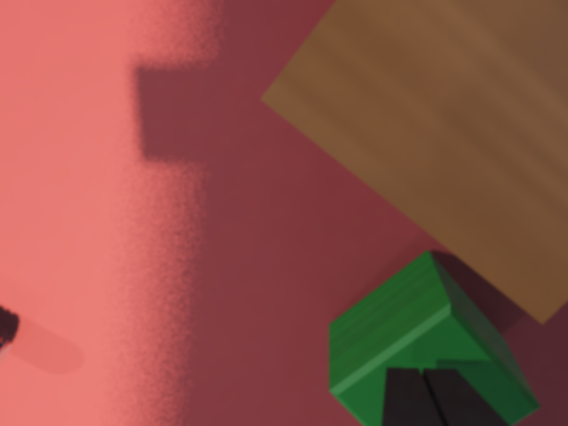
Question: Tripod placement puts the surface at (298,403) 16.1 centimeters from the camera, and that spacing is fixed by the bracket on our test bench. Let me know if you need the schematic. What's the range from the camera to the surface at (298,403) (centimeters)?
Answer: 16.1

